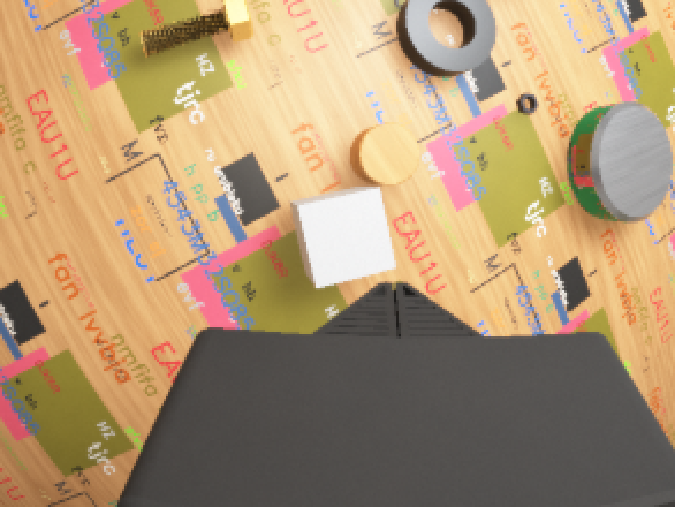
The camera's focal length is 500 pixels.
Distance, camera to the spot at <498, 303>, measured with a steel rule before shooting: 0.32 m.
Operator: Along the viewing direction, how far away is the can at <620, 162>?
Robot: 0.286 m
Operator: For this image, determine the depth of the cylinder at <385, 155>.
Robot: 0.264 m
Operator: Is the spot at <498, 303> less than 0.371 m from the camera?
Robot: yes
